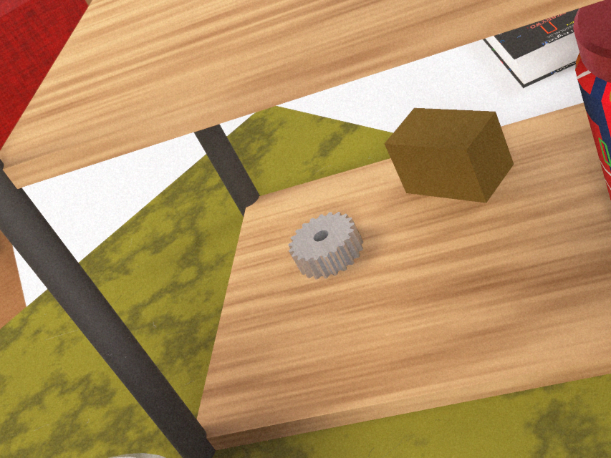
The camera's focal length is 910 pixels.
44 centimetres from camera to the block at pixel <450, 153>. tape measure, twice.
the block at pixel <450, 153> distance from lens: 44 centimetres.
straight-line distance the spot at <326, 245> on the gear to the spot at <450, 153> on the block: 7.6 centimetres.
